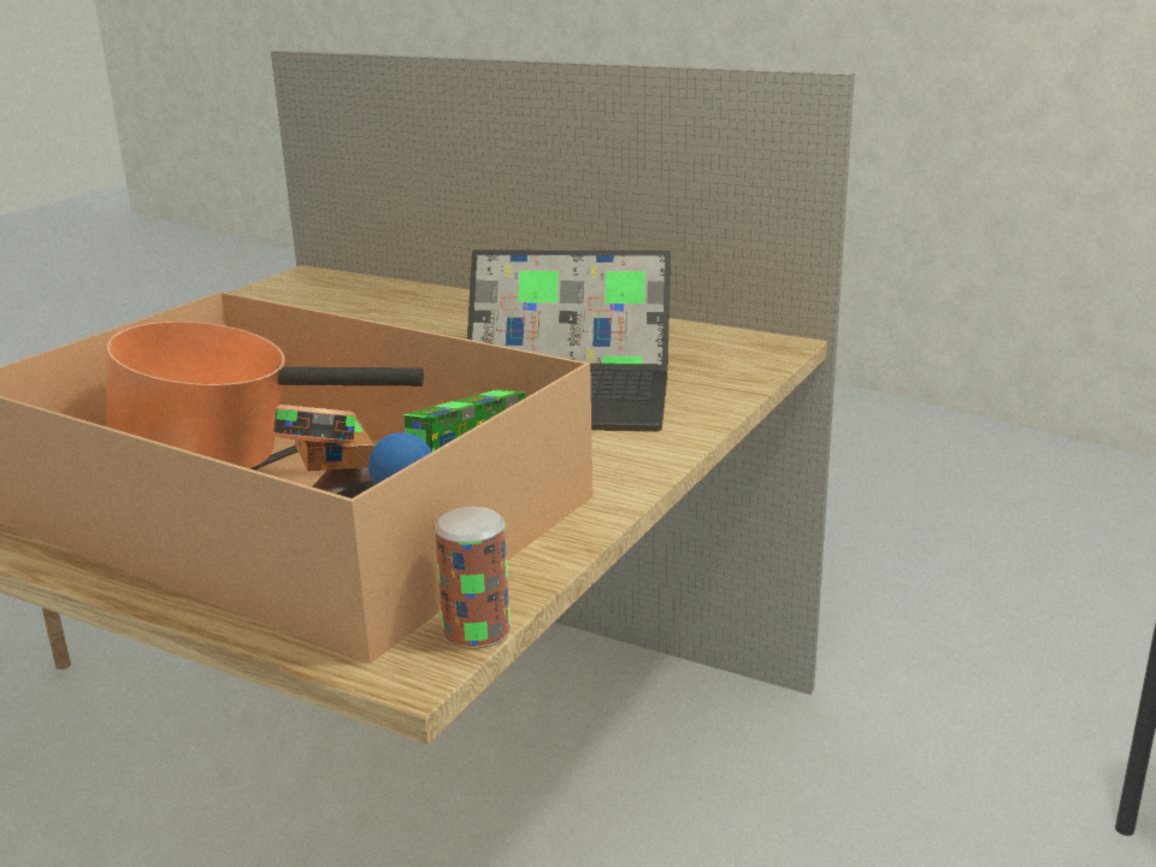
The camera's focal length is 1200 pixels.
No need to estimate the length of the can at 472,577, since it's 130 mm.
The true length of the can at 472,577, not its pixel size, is 130 mm.
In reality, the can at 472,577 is 63 mm wide.
